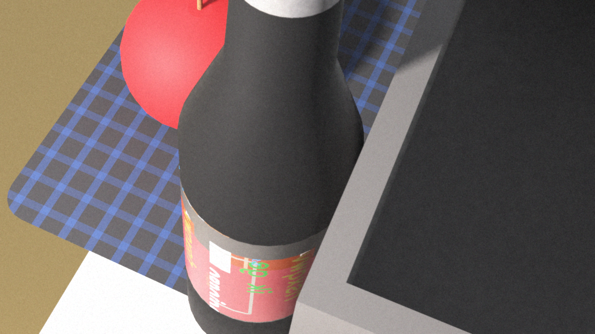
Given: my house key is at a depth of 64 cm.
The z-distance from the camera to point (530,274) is 42 cm.
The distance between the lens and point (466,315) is 40 cm.
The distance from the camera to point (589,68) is 48 cm.
